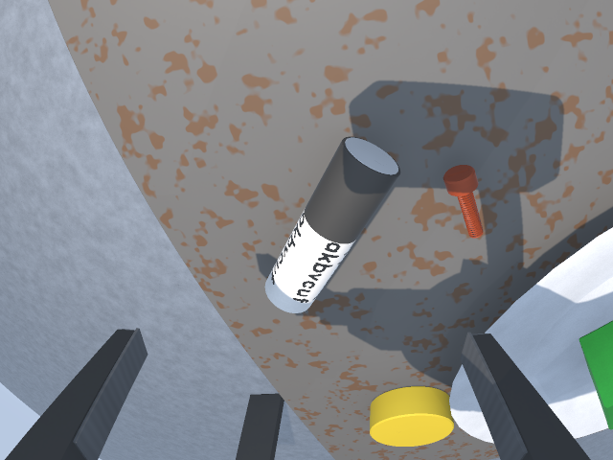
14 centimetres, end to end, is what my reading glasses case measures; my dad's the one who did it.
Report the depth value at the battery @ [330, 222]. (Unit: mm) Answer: About 119 mm.
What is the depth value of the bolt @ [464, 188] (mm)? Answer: About 115 mm.
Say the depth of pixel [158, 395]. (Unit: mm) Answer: About 2119 mm.
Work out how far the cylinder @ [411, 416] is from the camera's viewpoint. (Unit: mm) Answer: About 192 mm.
